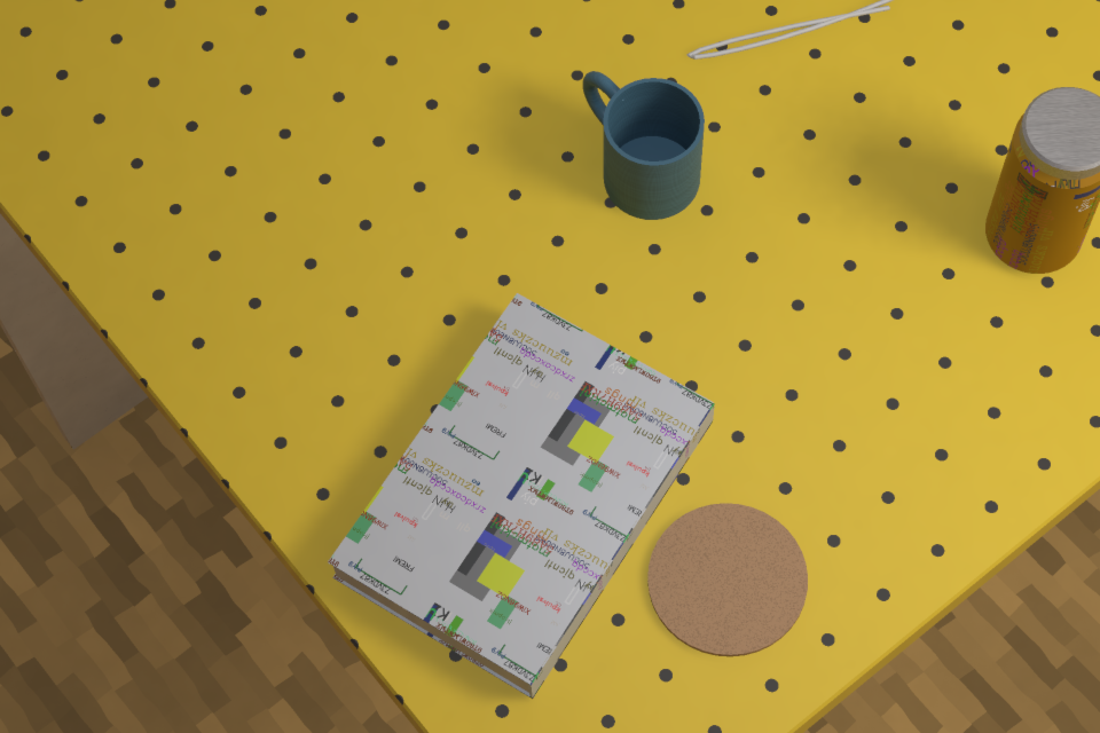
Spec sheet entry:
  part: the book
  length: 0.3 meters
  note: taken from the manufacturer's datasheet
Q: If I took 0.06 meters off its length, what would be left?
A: 0.24 meters
